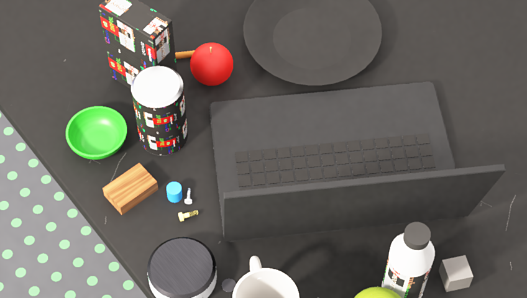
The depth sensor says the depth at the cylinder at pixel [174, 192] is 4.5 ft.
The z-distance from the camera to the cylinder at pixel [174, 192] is 4.5 ft.
